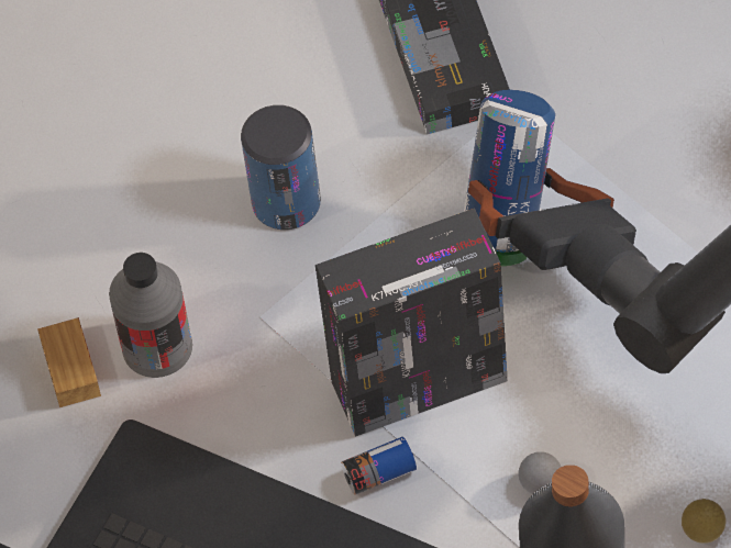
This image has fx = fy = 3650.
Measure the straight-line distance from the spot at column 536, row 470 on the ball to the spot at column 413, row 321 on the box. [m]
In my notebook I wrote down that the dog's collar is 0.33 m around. 0.18
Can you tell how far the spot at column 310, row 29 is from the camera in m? 3.58
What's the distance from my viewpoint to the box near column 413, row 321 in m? 3.2
